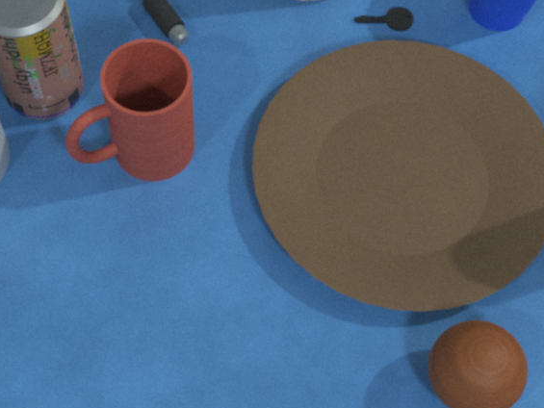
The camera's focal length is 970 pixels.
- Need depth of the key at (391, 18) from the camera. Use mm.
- Close to 837 mm.
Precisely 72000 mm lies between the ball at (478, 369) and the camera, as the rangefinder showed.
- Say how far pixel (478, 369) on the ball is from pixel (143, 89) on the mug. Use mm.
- About 327 mm, straight-line.
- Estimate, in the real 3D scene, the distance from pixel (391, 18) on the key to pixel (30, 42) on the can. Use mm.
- The distance is about 318 mm.
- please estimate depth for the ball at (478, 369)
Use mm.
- Roughly 641 mm. The 72000 mm figure must have the wrong number or unit.
